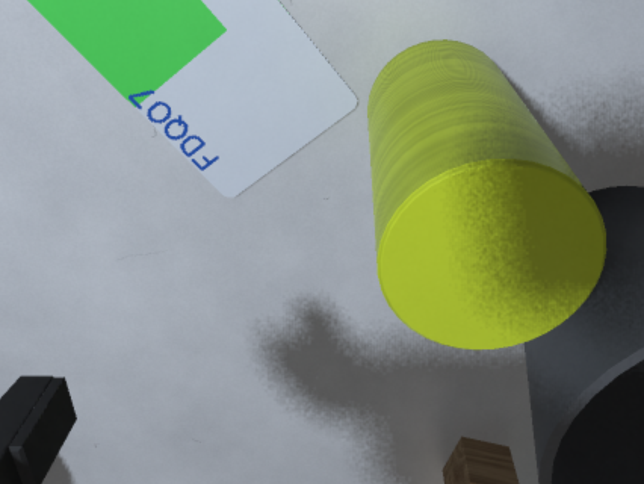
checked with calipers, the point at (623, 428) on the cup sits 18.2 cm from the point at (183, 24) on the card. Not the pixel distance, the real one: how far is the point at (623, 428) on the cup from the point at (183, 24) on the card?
18.2 cm.
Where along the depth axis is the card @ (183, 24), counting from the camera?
17.2 cm.
